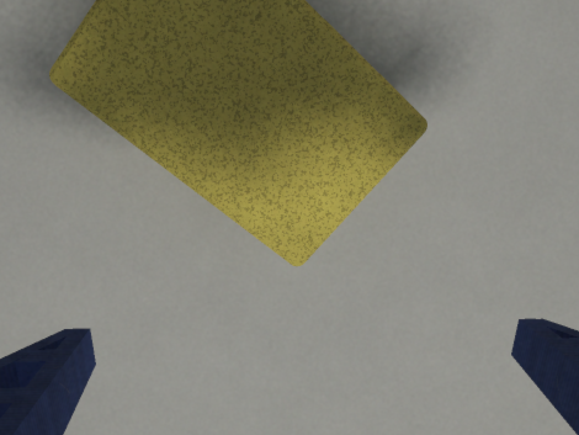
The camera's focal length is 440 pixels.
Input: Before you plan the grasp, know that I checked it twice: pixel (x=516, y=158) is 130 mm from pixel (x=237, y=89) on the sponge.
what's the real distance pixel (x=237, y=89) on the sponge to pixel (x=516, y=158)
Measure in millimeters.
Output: 130 mm
